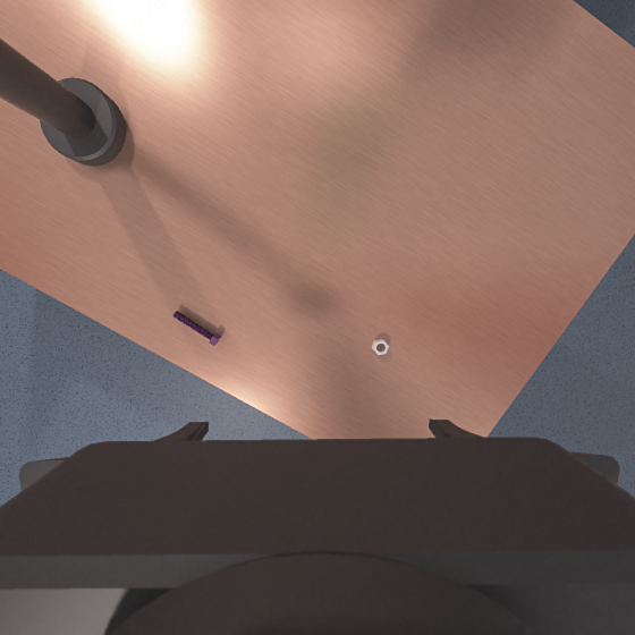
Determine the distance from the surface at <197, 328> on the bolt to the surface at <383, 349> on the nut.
10 inches

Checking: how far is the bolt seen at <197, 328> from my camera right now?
15 inches

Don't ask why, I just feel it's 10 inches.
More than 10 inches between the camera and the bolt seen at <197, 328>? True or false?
true

